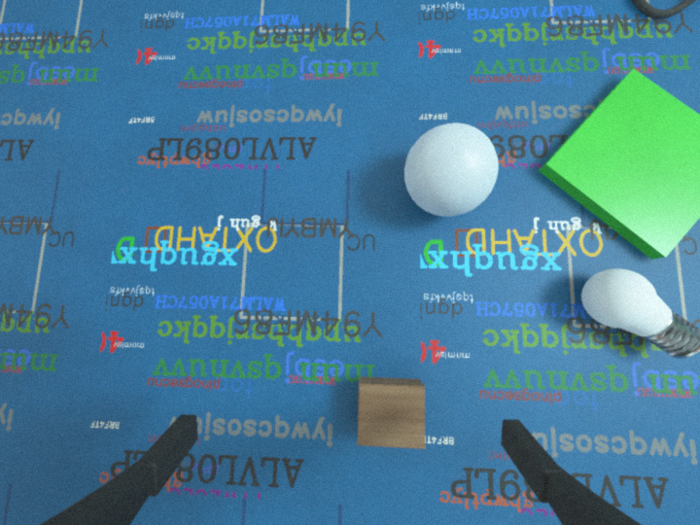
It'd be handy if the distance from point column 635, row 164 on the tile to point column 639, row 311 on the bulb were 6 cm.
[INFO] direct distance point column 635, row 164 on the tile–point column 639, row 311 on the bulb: 8 cm
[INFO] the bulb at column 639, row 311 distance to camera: 14 cm
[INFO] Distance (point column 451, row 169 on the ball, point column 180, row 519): 21 cm
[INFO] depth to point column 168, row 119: 20 cm
